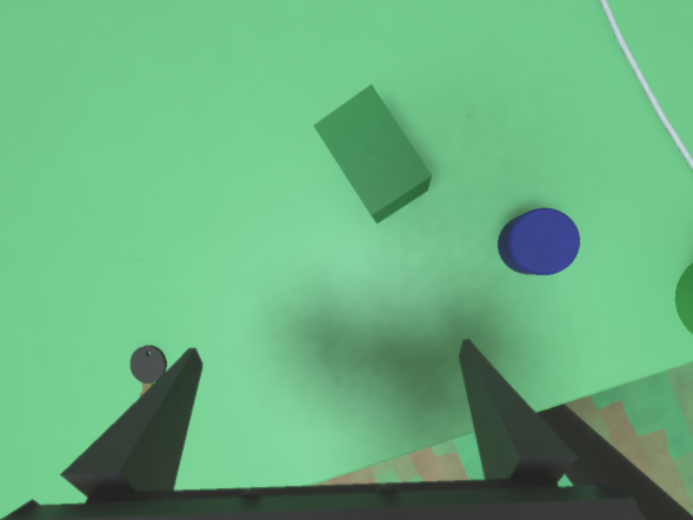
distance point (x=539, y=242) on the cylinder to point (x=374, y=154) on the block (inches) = 4
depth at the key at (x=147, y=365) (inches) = 11
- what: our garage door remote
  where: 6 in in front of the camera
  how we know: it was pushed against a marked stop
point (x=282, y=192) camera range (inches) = 10
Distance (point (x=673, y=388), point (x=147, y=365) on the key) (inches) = 42
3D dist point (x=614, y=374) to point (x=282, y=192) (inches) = 10
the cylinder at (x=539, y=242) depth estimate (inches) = 8
